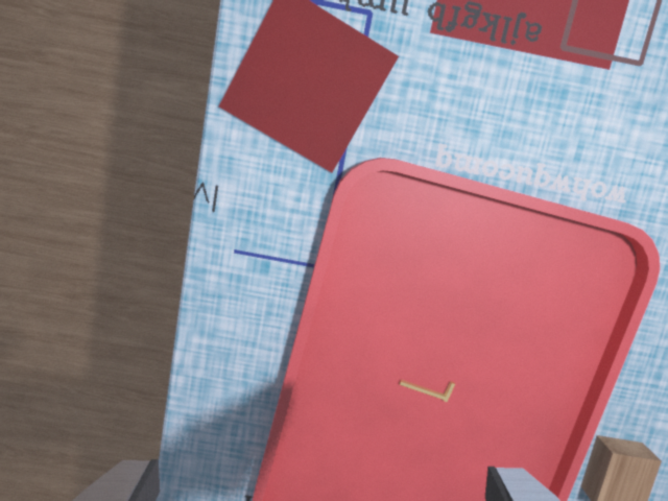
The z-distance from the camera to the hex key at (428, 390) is 36.9 centimeters.
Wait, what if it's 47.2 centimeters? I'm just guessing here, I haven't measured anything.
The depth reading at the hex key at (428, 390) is 36.9 centimeters.
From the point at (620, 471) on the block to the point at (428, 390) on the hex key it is 14.2 centimeters.
